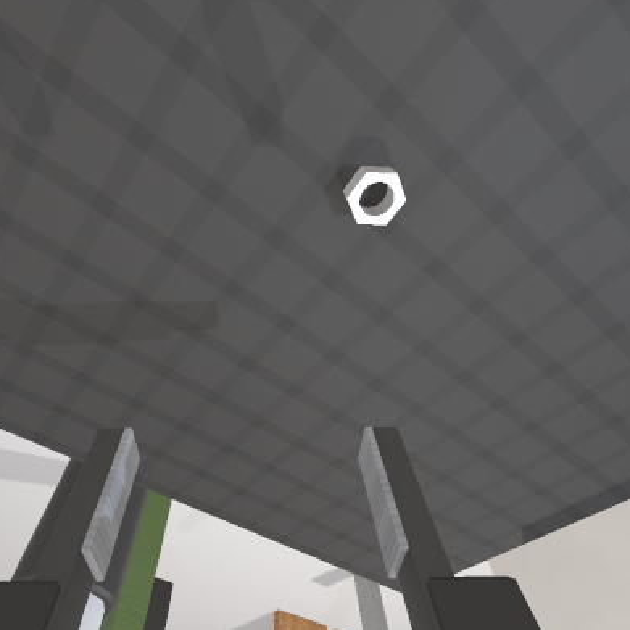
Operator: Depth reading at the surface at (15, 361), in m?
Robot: 0.184 m
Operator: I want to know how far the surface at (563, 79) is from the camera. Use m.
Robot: 0.144 m
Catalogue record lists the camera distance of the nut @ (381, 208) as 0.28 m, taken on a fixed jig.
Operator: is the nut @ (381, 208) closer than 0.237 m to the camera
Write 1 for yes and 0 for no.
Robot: 0
